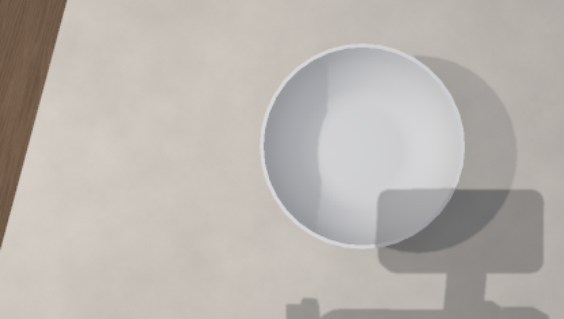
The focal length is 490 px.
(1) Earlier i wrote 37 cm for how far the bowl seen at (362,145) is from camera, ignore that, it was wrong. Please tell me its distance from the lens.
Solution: The camera is separated from the bowl seen at (362,145) by 42.1 cm.
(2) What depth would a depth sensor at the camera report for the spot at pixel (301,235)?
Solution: The camera is separated from the spot at pixel (301,235) by 42.8 cm.
